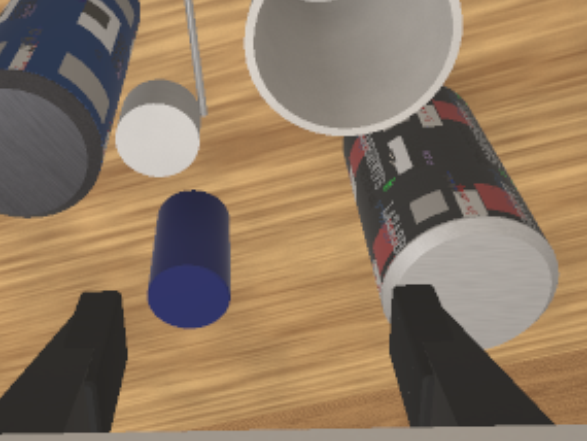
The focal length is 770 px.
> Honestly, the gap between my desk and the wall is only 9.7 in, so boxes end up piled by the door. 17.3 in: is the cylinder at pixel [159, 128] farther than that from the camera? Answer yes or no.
No
